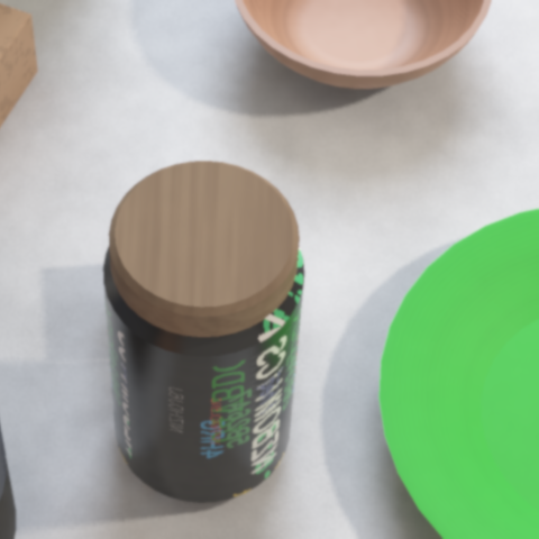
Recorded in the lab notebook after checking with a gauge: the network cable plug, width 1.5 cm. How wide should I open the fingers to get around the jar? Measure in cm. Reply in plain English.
Probably around 5.9 cm.
